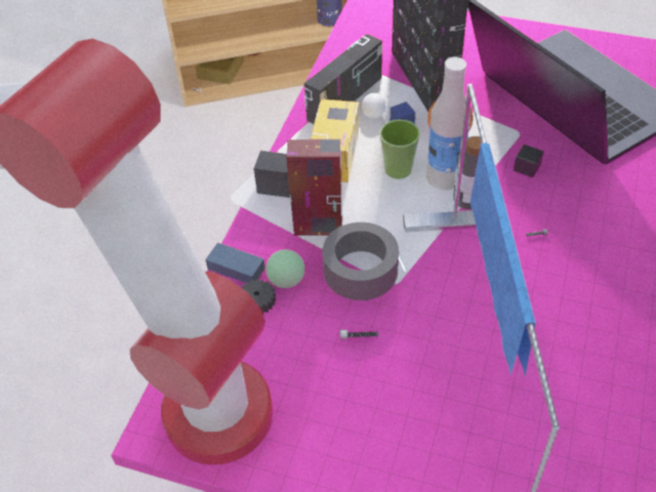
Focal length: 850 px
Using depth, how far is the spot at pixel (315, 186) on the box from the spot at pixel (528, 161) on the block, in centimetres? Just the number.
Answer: 37
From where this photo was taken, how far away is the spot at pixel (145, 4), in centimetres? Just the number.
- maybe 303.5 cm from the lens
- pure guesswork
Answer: 284.9
